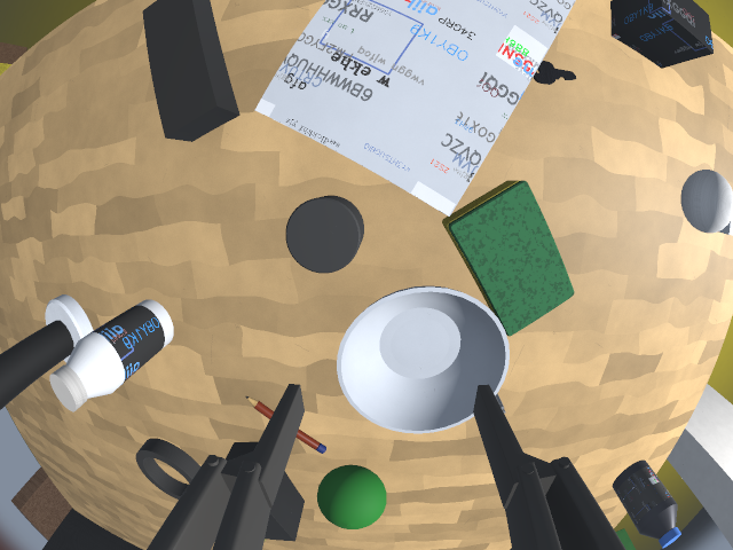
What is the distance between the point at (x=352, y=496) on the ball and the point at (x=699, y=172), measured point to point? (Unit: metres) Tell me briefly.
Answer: Around 0.412 m, point to point.
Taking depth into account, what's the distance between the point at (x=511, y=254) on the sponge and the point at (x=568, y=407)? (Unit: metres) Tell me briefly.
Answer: About 0.191 m apart.
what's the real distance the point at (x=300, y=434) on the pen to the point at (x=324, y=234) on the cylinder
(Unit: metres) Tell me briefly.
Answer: I get 0.192 m.
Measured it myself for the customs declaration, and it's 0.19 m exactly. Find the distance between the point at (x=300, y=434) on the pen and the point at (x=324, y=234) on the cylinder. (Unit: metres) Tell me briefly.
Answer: It comes to 0.19 m.
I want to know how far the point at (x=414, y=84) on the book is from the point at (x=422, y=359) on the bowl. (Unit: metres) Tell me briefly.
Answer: Straight line: 0.19 m.
